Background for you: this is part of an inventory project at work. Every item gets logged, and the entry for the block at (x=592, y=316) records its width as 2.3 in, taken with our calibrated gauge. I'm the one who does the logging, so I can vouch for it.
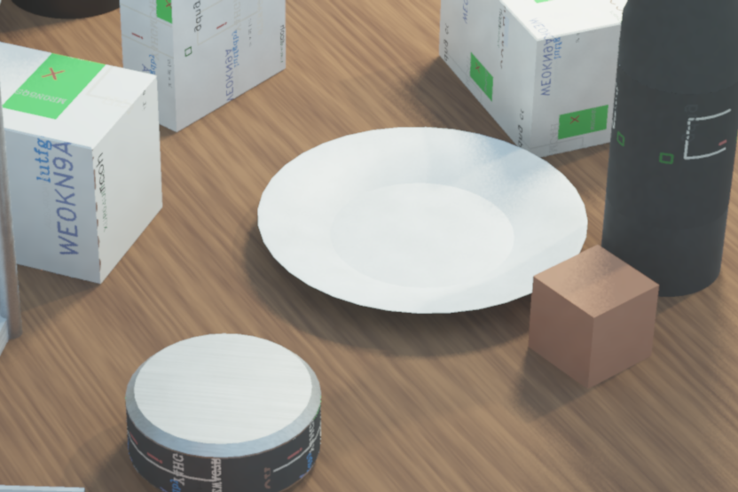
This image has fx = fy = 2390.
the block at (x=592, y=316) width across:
2.3 in.
